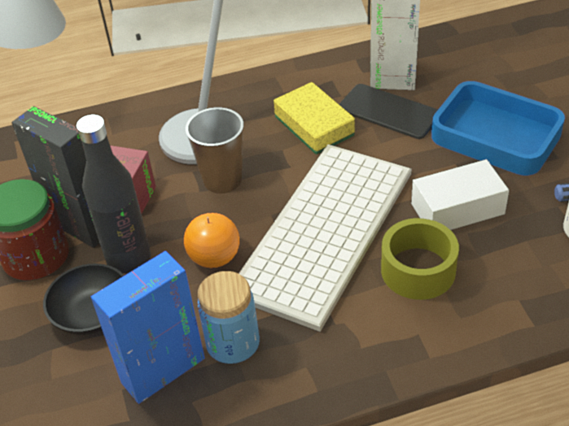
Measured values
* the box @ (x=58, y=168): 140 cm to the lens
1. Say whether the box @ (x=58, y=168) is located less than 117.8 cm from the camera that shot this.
no
